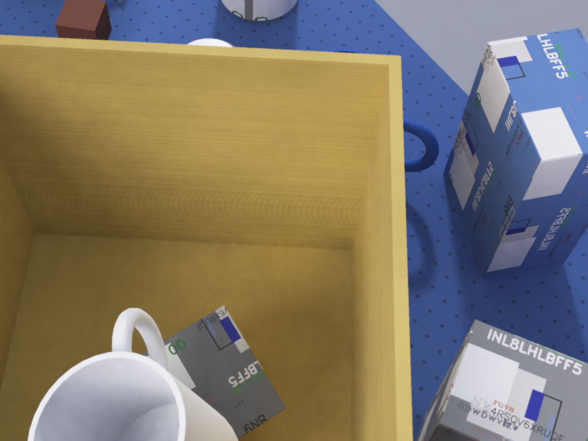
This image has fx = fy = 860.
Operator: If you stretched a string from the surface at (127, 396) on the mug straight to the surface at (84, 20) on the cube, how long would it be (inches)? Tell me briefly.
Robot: 15.4in or so.
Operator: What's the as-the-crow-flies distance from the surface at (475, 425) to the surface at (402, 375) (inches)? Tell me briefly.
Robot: Somewhere around 3in.
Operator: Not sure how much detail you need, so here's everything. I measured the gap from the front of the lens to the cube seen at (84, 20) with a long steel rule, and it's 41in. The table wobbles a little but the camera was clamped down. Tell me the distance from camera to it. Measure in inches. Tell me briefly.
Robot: 41in from the camera.
